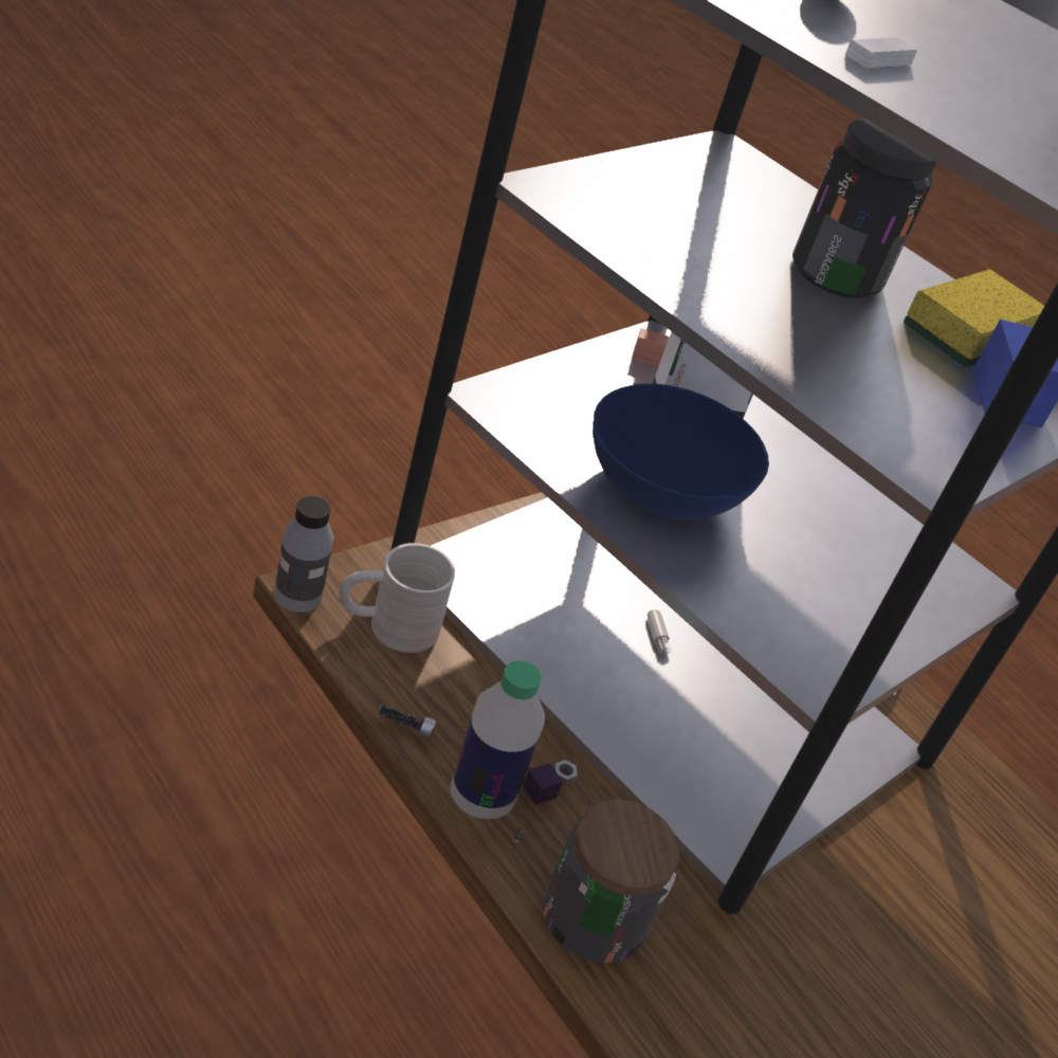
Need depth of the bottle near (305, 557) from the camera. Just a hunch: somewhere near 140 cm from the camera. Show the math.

Real span ~ 4.4 cm
Edge pixels: (282, 550), (330, 558)
Span in pixels = sqrt((330 - 282)**2 + (558 - 550)**2) = 49 px
Focal length ~ 1400 px
Depth = focal length * real span / span in pixels = 1400 * 4.4 / 49 = 125.7 cm
